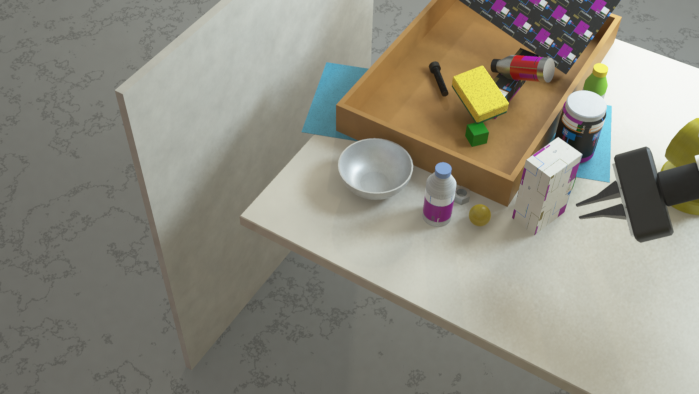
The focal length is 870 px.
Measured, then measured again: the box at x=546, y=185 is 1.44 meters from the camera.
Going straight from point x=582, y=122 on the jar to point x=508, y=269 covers 0.31 meters.
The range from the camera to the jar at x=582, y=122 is 1.57 meters.
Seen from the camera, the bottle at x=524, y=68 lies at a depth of 1.69 meters.
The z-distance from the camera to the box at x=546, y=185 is 1.44 meters.
